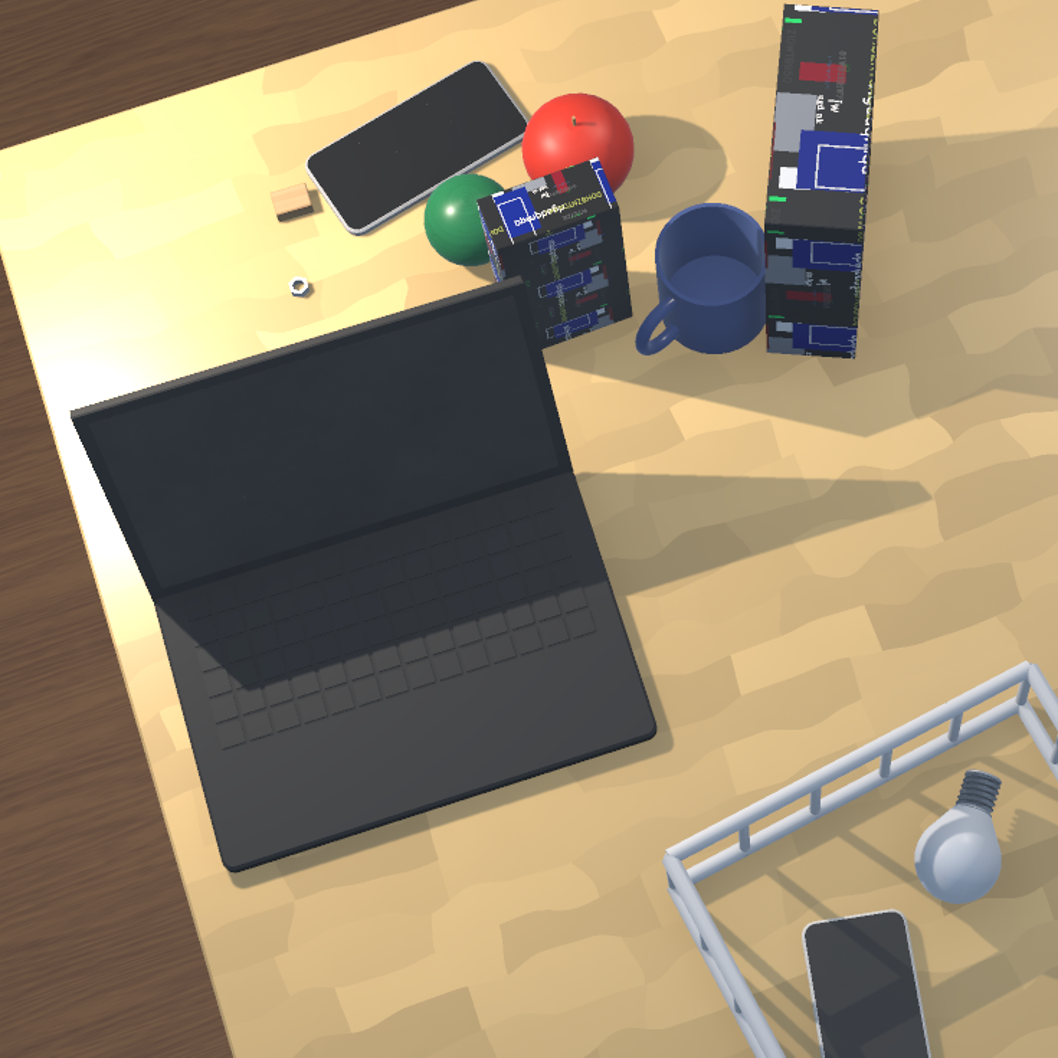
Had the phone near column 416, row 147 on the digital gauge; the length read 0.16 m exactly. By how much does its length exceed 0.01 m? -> 0.15 m
